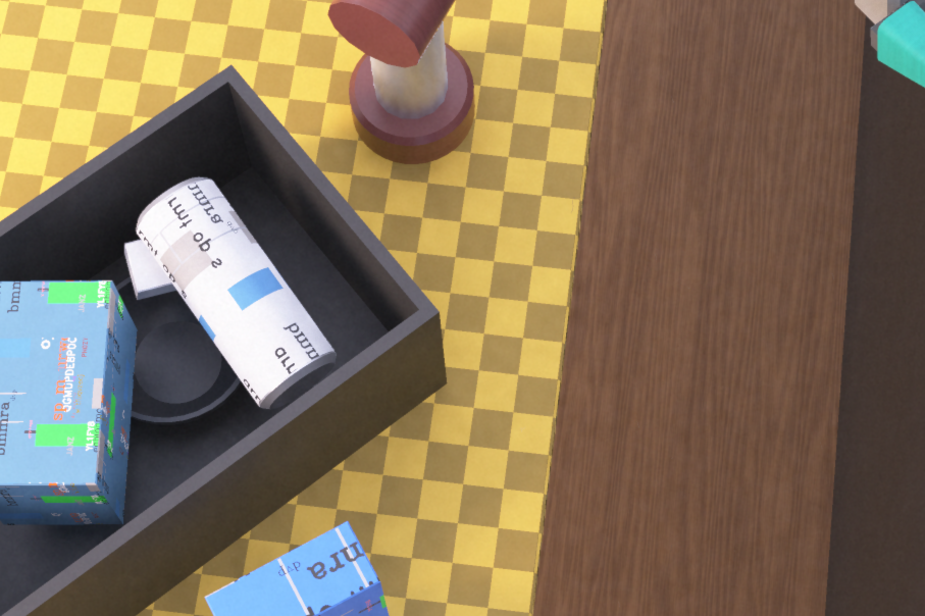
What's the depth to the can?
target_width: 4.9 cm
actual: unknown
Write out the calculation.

Actual size ≈ 5.3 cm
Edges: (196, 319), (273, 264)
Size in pixels = √((273 - 196)² + (319 - 264)²) = 95 px
Focal length ≈ 2190 px
Depth = focal length · actual size / size in pixels = 2190 · 5.3 / 95 = 122.2 cm
